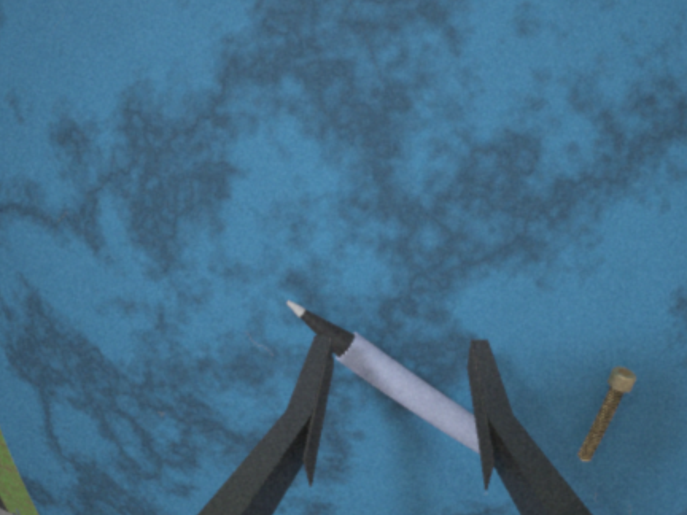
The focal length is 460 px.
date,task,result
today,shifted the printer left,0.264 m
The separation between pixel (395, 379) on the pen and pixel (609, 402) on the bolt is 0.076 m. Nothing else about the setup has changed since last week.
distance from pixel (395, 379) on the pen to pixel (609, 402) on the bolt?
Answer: 0.076 m, going by the figure you gave.
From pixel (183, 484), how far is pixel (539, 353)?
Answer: I get 0.157 m.
